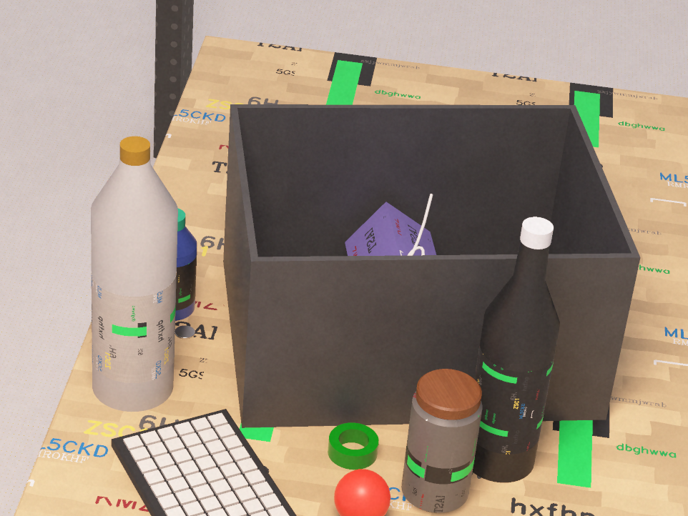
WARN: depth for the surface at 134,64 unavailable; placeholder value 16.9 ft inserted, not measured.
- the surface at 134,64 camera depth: 14.1 ft
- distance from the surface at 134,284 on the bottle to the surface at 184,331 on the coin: 0.7 ft
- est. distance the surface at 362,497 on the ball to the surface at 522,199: 1.7 ft
